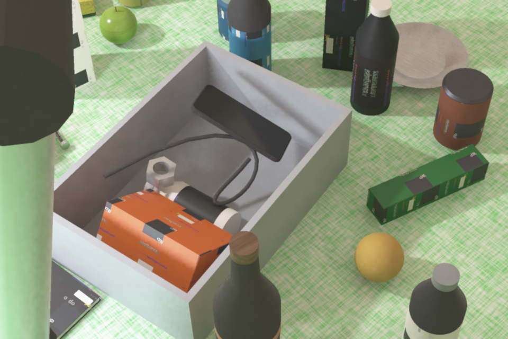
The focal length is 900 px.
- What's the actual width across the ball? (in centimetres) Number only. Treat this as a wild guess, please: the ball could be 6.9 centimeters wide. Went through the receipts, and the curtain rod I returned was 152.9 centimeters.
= 6.5
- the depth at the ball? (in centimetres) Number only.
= 117.5
